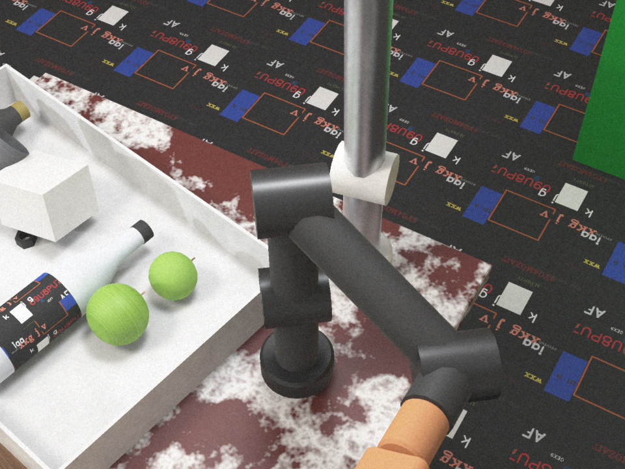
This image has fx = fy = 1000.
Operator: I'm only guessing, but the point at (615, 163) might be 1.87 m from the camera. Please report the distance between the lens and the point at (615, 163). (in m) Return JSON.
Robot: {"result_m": 2.29}
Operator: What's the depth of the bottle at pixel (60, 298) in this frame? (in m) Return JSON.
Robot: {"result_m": 1.27}
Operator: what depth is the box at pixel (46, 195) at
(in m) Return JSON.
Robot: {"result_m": 1.33}
